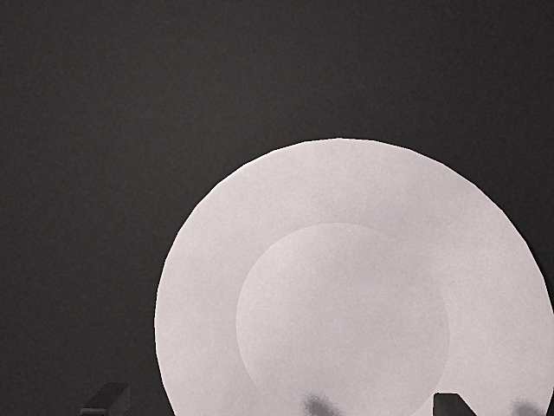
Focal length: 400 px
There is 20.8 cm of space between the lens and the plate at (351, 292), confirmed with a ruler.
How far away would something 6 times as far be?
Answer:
124.8 cm
